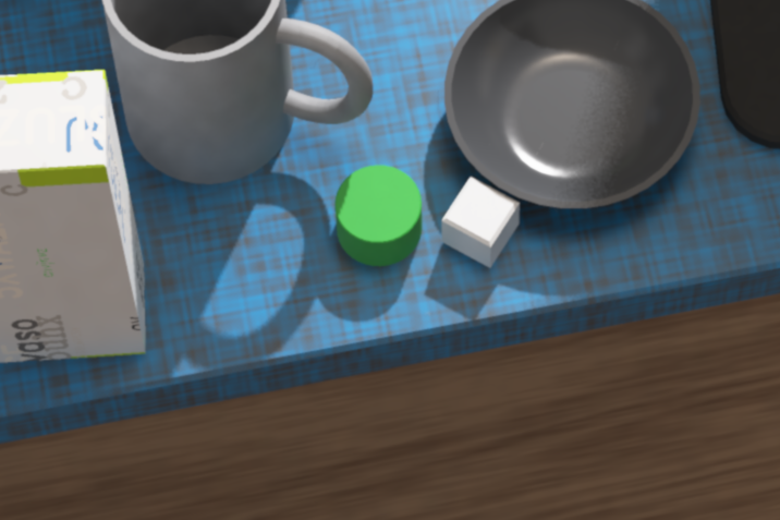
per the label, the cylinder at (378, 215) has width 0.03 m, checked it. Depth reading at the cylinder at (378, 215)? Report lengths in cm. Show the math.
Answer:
Real size = 3.0 cm (from the question)
Edges: (336, 217), (421, 213)
Size in pixels = √((421 − 336)² + (217 − 213)²) = 85 px
Focal length ≈ 3350 px
Distance from the camera = focal length × real size ÷ size in pixels = 3350 × 3.0 ÷ 85 = 118.2 cm
